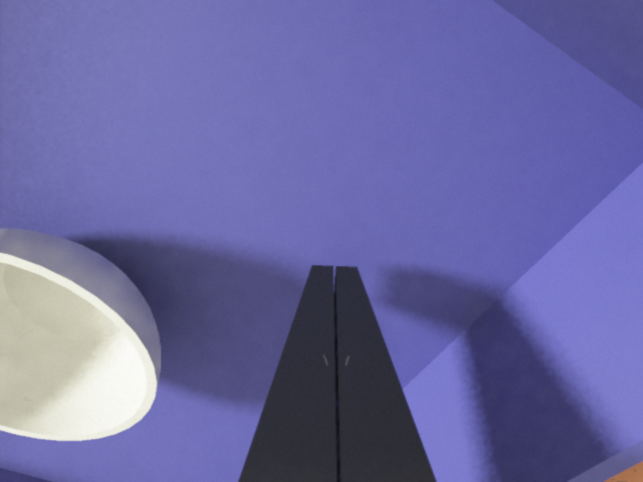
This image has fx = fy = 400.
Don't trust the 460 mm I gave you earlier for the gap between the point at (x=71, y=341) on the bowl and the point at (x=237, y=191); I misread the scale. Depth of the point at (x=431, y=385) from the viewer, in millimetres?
roughly 157 mm
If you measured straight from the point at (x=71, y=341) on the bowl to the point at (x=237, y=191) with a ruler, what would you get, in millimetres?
roughly 96 mm
